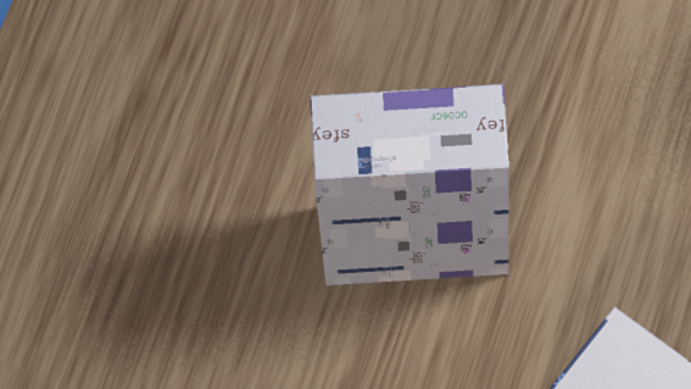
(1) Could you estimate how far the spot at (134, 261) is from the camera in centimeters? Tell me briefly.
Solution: Roughly 254 centimeters.
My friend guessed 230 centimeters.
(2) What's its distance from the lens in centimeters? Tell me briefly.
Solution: Close to 254 centimeters.
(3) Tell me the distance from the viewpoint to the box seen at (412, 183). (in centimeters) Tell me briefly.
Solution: About 239 centimeters from the camera.
